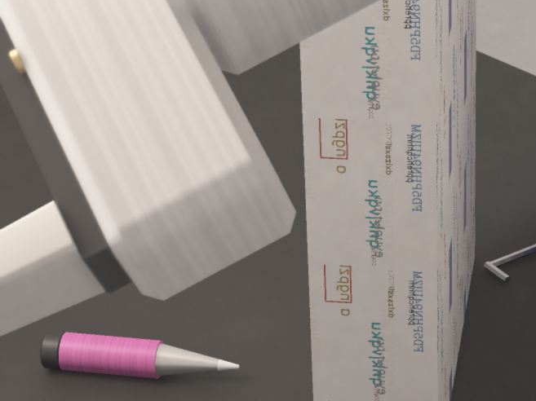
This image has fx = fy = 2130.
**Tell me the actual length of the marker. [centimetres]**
Approximately 9.6 cm.

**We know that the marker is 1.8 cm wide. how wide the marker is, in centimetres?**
1.8 cm.

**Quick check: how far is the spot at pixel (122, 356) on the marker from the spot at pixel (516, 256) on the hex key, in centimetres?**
Approximately 22.8 cm.

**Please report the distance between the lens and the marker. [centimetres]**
Approximately 105.1 cm.

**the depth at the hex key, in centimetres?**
Approximately 115.3 cm.

